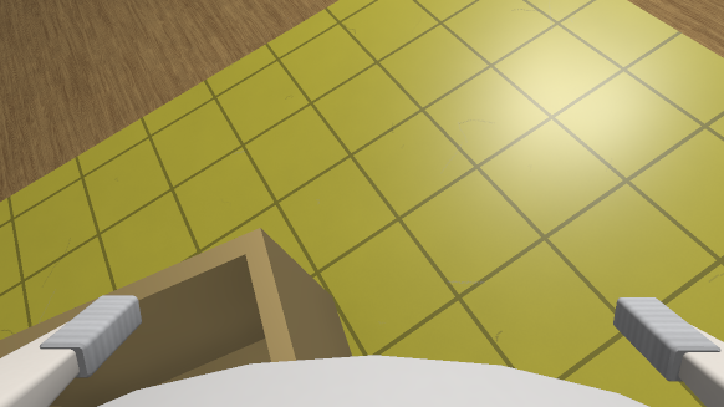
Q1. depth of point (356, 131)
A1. about 24.7cm

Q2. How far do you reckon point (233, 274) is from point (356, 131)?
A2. about 13.3cm

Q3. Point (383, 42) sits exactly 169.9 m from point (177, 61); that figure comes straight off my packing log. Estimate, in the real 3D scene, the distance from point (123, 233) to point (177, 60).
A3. about 170.4cm

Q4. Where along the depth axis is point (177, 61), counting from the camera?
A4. about 172.5cm

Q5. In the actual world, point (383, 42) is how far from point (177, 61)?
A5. That 169.9 m doesn't fit this picture. I'd estimate 169.9cm.

